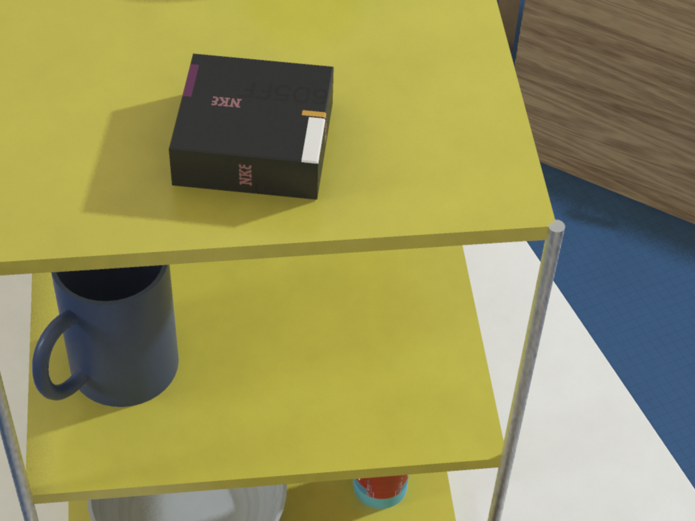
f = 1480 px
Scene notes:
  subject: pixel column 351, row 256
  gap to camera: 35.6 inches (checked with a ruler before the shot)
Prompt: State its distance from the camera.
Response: 35.6 inches

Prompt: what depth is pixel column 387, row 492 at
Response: about 39.3 inches

